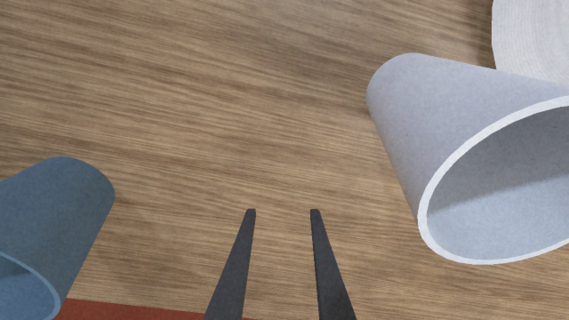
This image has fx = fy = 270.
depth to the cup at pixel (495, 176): 129 mm.
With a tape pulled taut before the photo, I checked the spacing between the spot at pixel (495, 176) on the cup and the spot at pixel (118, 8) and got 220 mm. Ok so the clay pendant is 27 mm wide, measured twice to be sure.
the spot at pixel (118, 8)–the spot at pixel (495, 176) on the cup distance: 220 mm.
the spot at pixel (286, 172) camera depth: 215 mm.
